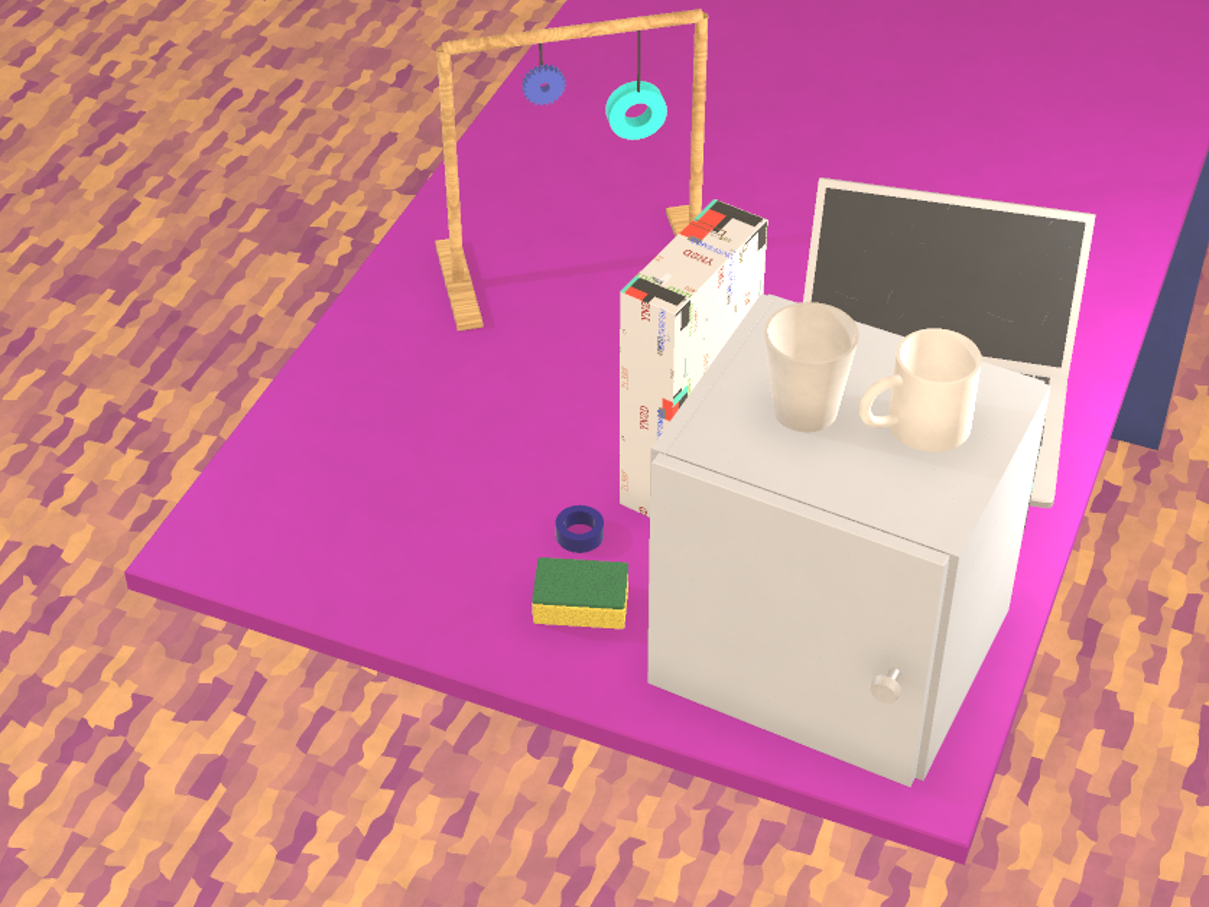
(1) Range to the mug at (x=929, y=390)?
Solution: 1.82 m
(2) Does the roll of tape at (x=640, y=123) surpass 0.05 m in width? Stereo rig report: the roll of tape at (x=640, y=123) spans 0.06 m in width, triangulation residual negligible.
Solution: Yes
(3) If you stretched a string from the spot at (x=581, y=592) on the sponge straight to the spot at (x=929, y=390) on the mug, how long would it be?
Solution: 0.44 m
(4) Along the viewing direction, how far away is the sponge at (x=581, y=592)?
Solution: 2 m
